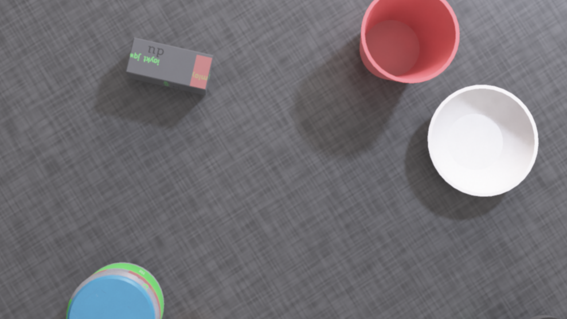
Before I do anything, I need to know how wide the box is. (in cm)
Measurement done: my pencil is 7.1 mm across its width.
3.6

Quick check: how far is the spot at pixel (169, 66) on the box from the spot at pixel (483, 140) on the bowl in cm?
30.2

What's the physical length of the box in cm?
7.3

